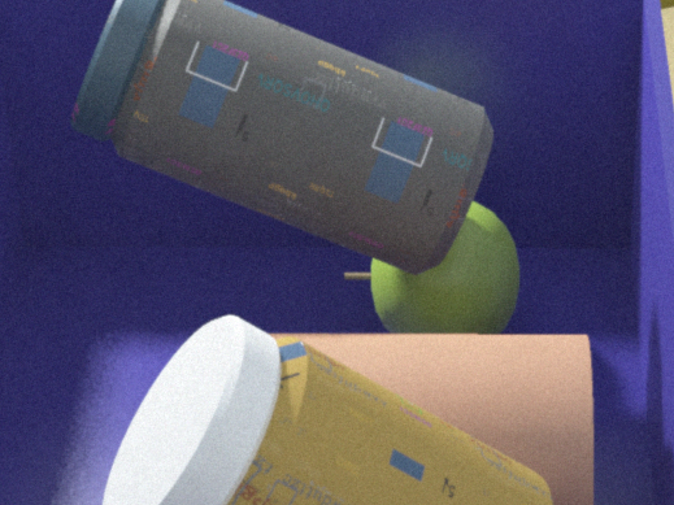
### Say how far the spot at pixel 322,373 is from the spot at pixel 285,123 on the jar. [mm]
181

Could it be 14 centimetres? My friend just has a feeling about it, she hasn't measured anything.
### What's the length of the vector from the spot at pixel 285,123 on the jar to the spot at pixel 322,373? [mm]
181

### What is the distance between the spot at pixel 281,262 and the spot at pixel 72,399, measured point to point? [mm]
114

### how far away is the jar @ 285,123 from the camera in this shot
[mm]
773

